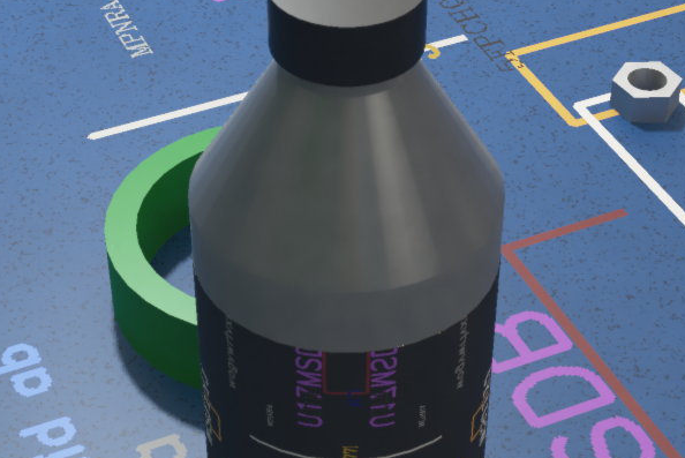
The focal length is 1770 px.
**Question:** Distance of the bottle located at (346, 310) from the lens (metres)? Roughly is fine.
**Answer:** I'd estimate 0.34 m.

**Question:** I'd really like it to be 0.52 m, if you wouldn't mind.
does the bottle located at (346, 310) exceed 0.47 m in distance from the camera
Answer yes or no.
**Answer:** No.

